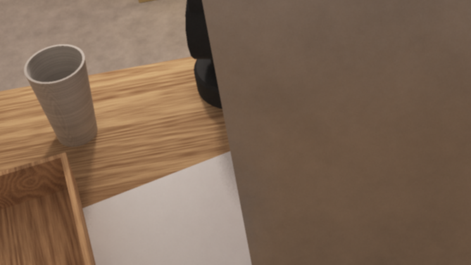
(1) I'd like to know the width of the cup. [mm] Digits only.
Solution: 63
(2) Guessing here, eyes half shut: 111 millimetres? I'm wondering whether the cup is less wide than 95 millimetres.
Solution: yes
